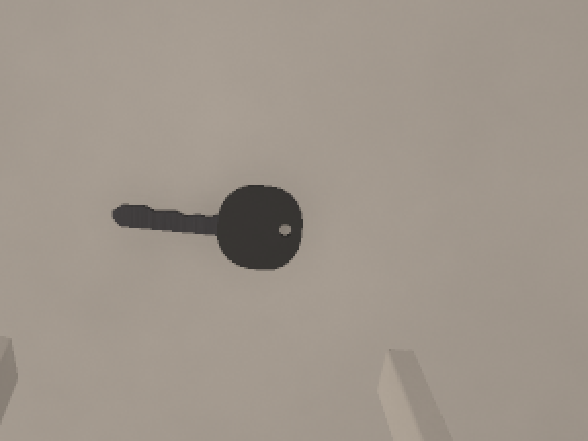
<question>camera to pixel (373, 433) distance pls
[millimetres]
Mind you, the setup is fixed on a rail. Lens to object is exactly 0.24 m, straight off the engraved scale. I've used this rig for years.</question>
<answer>240 millimetres</answer>
